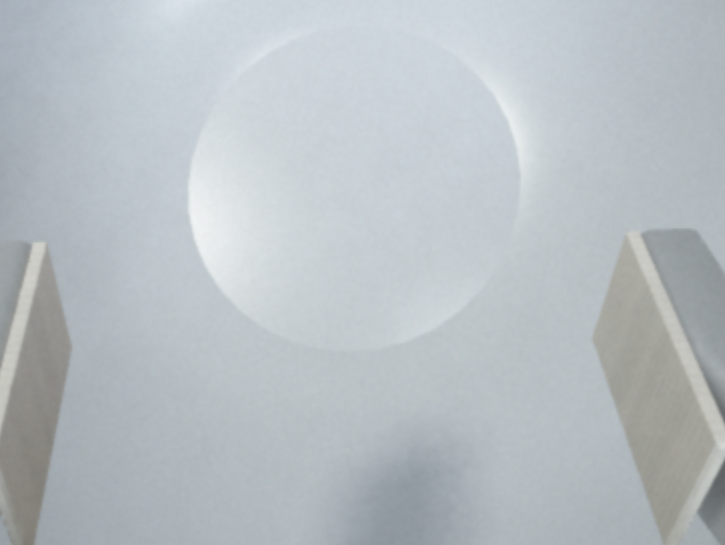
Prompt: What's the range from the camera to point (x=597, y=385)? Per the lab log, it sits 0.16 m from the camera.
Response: 0.16 m

